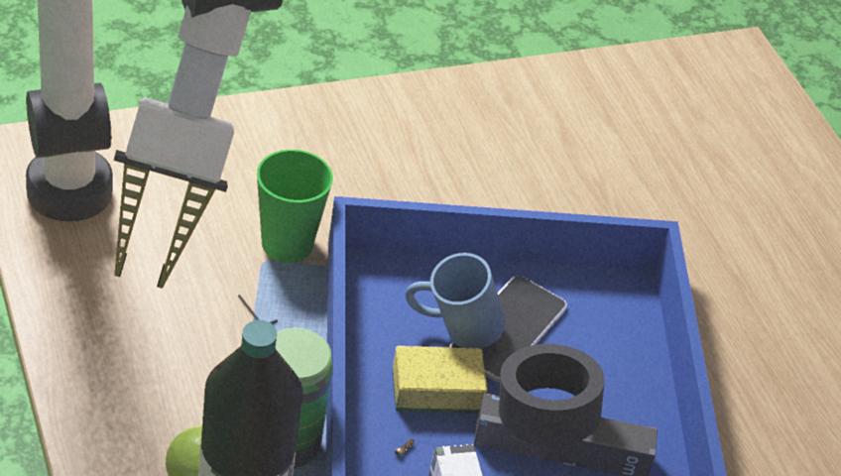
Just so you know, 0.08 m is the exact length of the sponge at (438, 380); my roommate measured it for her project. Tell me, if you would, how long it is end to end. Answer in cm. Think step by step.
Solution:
Actual size = 8.0 cm (from the question)
Answer: 8.0 cm
